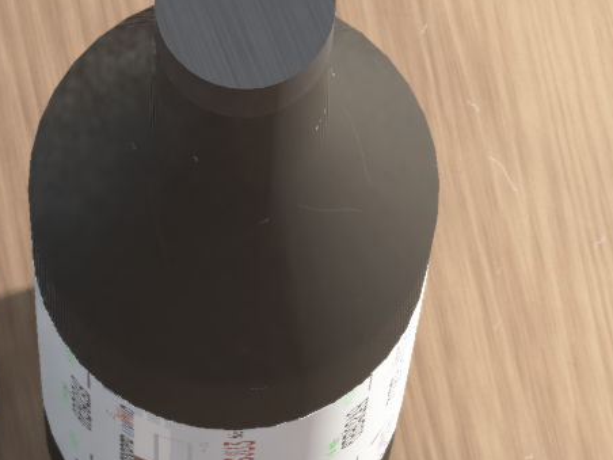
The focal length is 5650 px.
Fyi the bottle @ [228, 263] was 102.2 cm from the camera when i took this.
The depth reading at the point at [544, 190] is 125.9 cm.
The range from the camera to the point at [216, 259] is 102.1 cm.
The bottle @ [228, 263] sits 102.2 cm from the camera.
